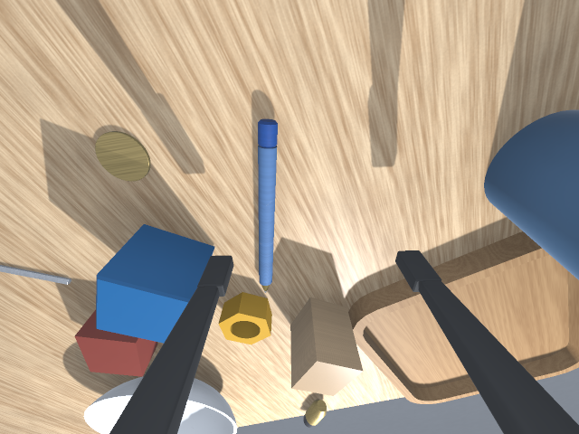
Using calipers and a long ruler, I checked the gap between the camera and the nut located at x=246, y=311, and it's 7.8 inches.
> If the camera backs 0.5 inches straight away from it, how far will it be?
8.3 inches
